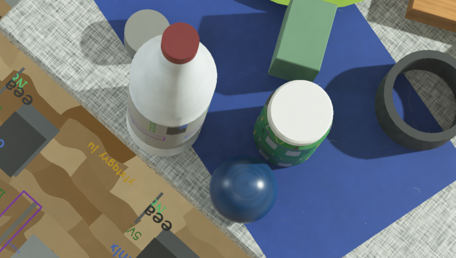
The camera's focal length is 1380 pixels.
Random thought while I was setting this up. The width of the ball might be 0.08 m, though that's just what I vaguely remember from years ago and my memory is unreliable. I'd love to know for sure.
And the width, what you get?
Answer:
0.066 m, roughly.
